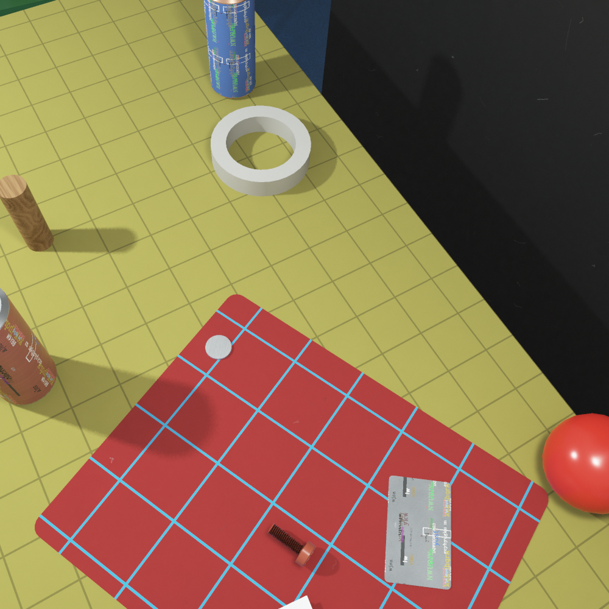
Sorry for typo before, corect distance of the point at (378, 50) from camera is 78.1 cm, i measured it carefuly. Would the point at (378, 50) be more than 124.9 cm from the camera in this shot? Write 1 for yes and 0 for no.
0
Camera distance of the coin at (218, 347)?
It's 46.2 cm away.
